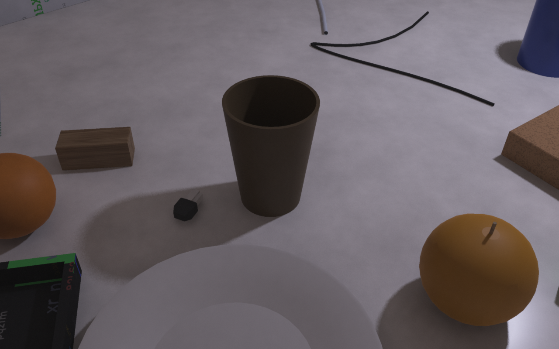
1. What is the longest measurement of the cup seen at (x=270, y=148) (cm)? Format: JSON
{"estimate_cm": 12.3}
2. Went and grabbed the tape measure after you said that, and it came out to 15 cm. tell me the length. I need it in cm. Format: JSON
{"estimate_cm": 15}
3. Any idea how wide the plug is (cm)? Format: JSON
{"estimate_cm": 2.4}
